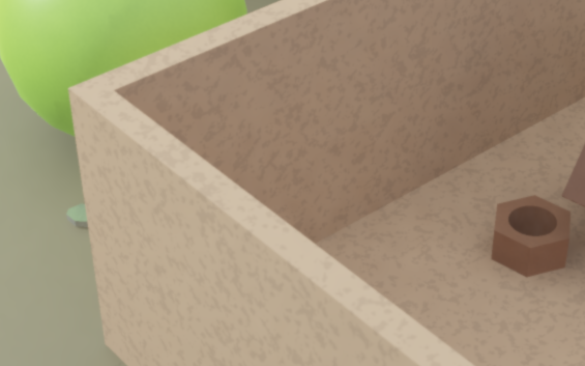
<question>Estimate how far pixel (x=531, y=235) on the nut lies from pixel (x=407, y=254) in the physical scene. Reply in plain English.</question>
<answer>That's roughly 3.5cm.</answer>
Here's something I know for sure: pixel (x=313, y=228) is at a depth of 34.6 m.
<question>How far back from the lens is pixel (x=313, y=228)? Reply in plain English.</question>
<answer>I think there's been a mix-up: it looks like 34.6cm, not 34.6 m.</answer>
